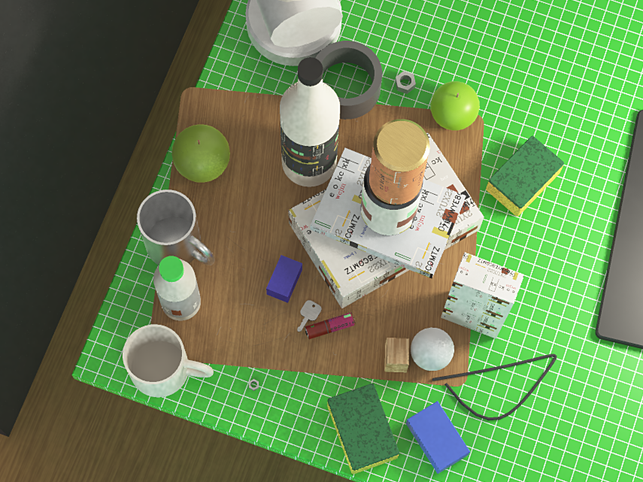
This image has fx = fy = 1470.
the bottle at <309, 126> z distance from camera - 182 cm.
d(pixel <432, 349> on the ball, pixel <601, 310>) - 24 cm.
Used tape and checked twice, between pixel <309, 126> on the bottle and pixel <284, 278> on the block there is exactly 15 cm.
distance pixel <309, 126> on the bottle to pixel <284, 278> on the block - 15 cm.
